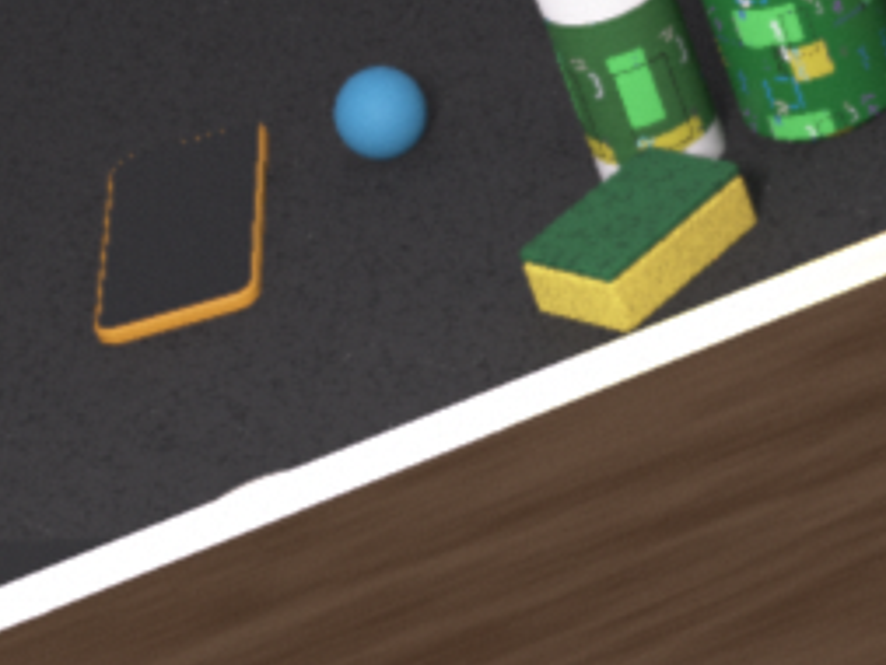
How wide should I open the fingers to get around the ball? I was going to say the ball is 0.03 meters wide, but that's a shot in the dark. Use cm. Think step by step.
Distance from the camera ≈ 271.4 cm
Opposite edges: (337, 113), (425, 113)
Apparent size = 425 - 337 = 88 px
Focal length ≈ 5920 px
Actual size = distance from the camera × apparent size / focal length = 271.4 × 88 / 5920 = 4.0 cm
